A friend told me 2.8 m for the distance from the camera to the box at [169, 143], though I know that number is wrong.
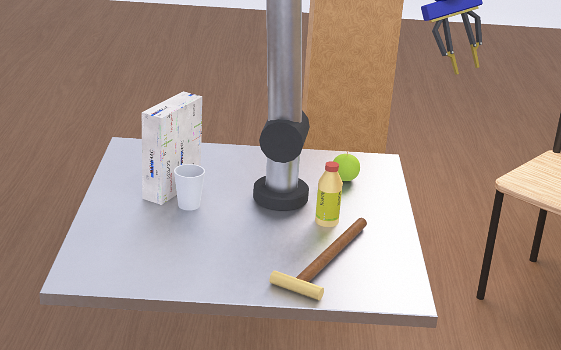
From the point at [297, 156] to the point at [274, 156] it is 0.06 m.
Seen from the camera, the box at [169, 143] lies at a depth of 2.04 m.
